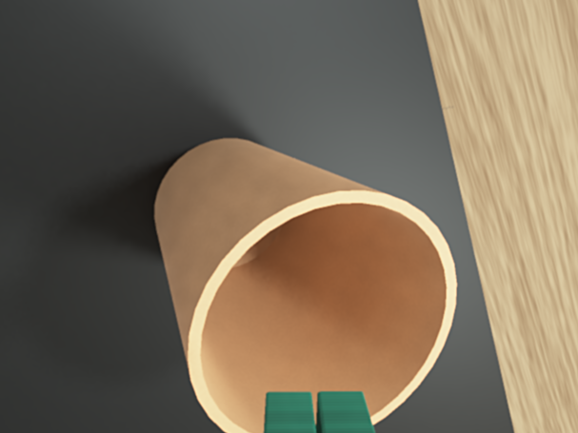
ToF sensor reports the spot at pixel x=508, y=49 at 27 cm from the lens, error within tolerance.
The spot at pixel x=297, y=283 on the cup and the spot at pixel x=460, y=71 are 10.5 cm apart.
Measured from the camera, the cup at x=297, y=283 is 23.6 cm away.
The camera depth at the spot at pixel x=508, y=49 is 27 cm.
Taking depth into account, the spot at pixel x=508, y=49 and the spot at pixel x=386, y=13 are 5.9 cm apart.
